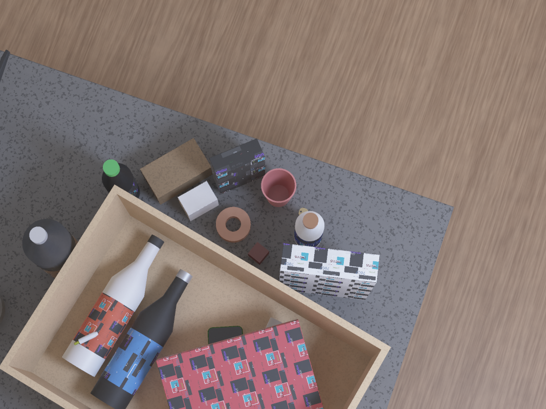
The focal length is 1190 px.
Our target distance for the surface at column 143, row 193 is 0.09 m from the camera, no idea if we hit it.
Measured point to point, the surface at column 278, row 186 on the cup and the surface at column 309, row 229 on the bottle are 0.2 m apart.
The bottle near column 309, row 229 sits 2.3 m from the camera.
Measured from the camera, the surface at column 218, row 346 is 2.28 m away.
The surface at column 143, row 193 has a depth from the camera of 2.48 m.
